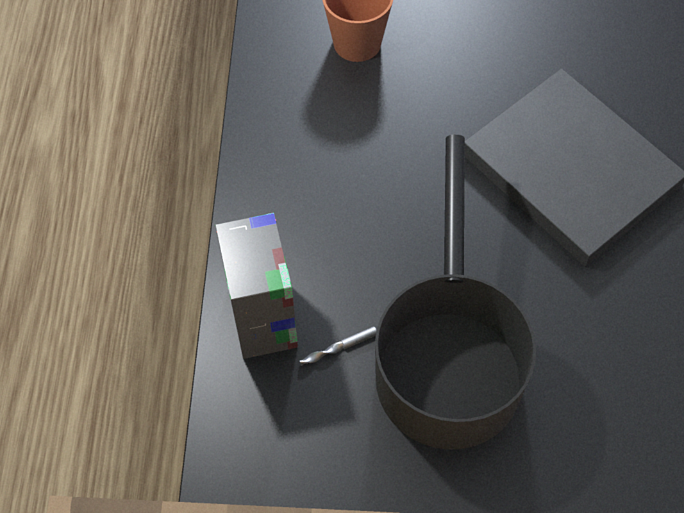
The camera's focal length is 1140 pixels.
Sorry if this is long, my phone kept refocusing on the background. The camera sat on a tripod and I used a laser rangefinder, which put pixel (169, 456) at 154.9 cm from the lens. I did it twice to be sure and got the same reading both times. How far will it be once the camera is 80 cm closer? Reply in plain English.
It works out to 74.9 cm.
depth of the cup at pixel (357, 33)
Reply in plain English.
109.5 cm.
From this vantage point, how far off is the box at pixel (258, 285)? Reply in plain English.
The depth is 89.6 cm.
